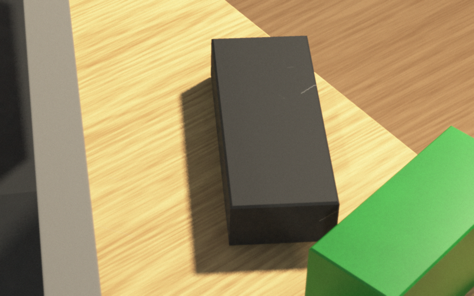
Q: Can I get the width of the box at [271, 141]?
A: 4 centimeters
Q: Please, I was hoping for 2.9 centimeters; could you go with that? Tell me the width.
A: 4 centimeters
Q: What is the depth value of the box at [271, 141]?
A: 49.6 centimeters
